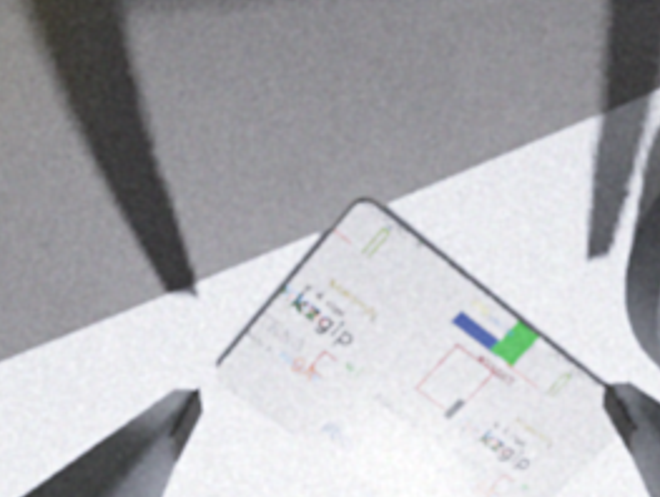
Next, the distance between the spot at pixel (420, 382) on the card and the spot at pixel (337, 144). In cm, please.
5.6 centimetres

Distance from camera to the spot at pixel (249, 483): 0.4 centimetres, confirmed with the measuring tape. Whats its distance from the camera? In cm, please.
0.4 centimetres can't be right. It looks like about 16 centimetres.

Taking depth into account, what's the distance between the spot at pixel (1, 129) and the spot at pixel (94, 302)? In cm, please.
4.4 centimetres

